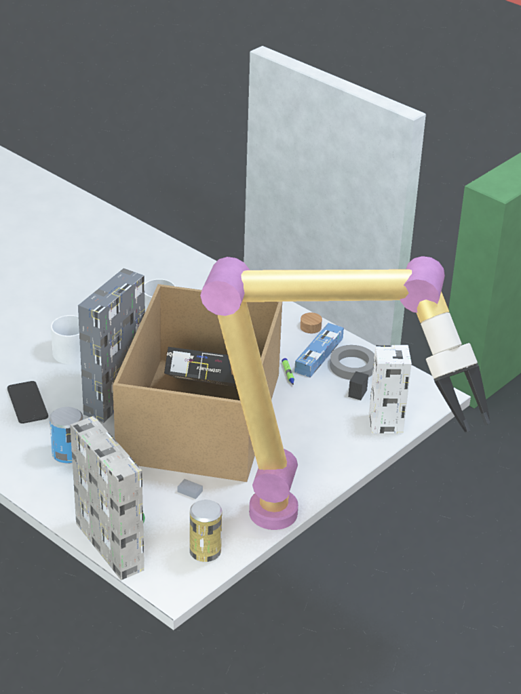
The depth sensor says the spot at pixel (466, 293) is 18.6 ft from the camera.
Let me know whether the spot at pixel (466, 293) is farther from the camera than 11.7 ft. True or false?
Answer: true
